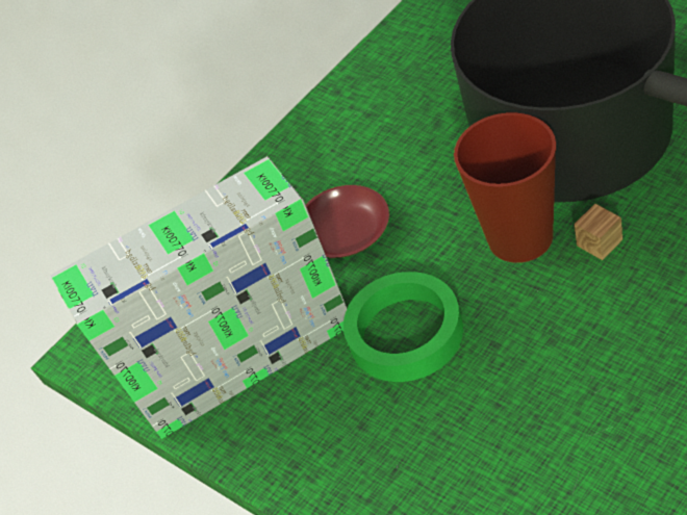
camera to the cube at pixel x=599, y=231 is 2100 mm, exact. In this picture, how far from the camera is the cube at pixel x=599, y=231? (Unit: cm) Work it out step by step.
Depth ≈ 210.0 cm (from the question)
No estimate is needed, so the answer is 210.0 cm.
